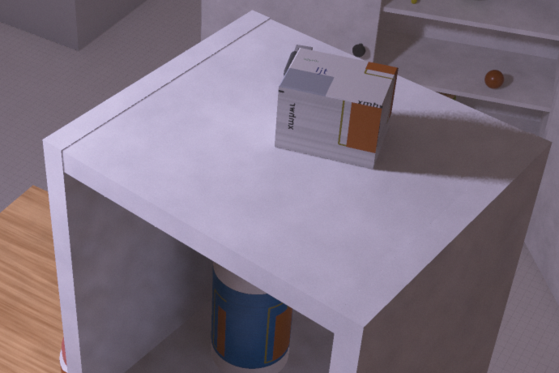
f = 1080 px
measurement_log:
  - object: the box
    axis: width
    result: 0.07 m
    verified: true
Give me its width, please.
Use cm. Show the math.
True size = 7.0 cm (from the question)
No estimate is needed, so the answer is 7.0 cm.
